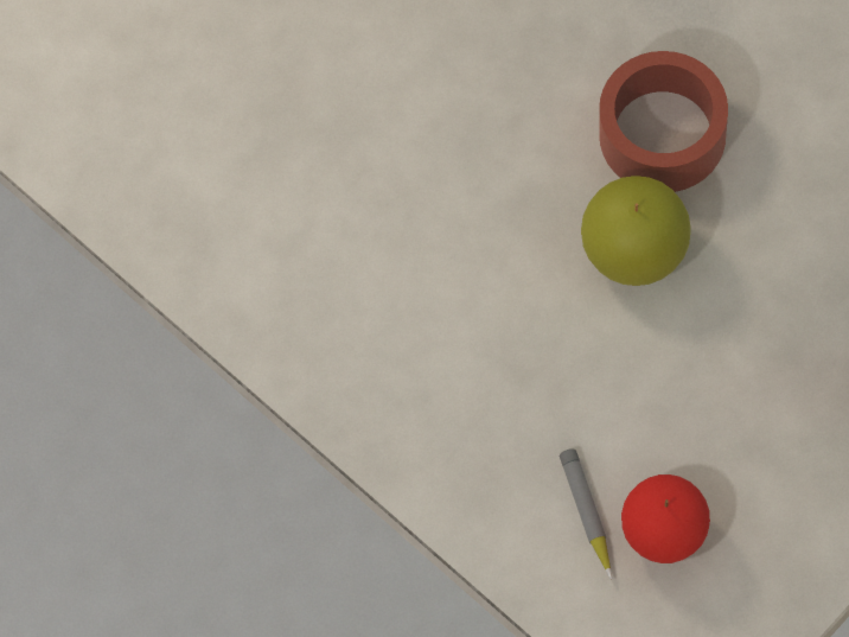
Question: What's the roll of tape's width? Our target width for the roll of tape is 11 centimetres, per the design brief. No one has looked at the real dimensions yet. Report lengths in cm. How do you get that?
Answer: Distance from the camera: about 242.1 cm
Opposite edges: (599, 121), (726, 121)
Size in the image = 726 - 599 = 127 px
Focal length: about 3150 px
Physical size = distance from the camera * size in the image / focal length = 242.1 * 127 / 3150 = 9.8 cm
